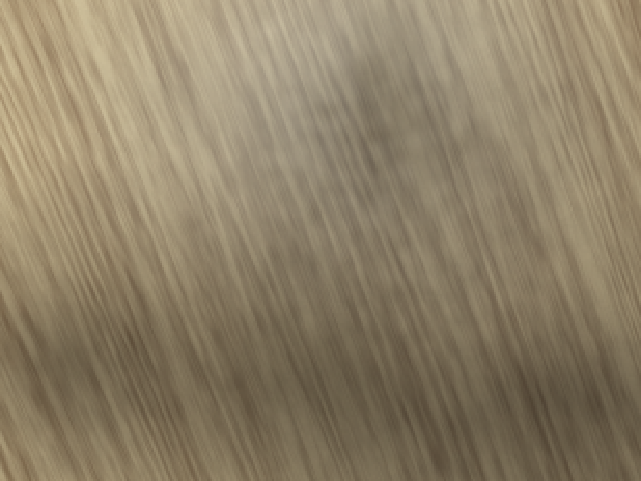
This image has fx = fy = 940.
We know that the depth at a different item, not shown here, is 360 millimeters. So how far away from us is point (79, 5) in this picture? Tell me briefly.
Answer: Approximately 200 millimeters.
